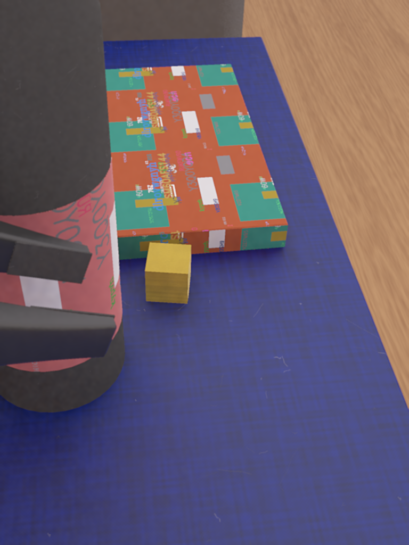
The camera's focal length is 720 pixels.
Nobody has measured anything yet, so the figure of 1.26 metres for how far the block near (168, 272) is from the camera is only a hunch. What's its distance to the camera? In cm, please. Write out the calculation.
True size ≈ 3.1 cm
Edge pixels: (145, 271), (190, 274)
Size in the image = √((190 - 145)² + (274 - 271)²) = 45 px
Depth = focal length · true size / size in the image = 720 · 3.1 / 45 = 49.6 cm
